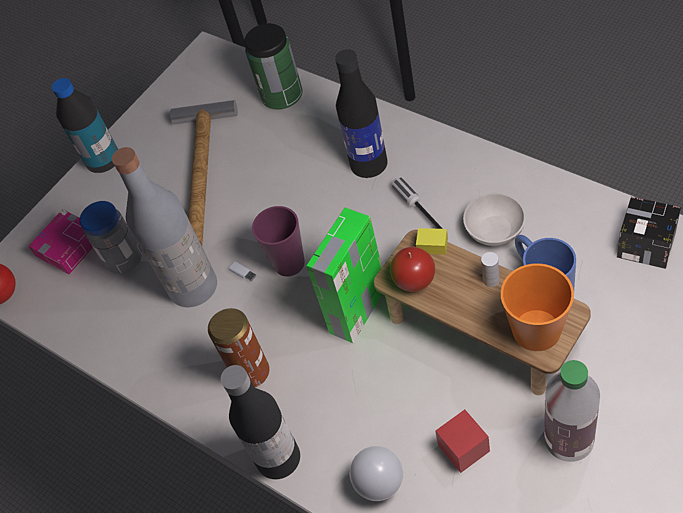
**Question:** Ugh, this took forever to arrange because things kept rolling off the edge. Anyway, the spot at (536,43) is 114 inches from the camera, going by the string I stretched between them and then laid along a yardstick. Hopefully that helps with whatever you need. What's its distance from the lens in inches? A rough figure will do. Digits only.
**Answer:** 114

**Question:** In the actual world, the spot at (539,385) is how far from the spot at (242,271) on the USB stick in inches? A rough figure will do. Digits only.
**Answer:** 21

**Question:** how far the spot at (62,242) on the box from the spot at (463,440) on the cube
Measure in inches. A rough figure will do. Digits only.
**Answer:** 32

